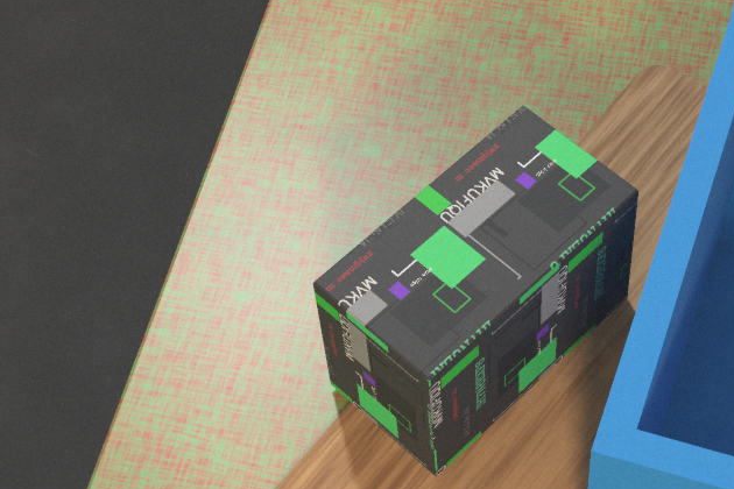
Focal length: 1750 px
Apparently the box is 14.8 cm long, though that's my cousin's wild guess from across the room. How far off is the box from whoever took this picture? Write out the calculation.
Real span: about 14.0 cm
Edge pixels: (351, 402), (603, 165)
Span in pixels = sqrt((603 - 351)^2 + (402 - 165)^2) = 346 px
Depth = focal length * real span / span in pixels = 1750 * 14.0 / 346 = 70.8 cm
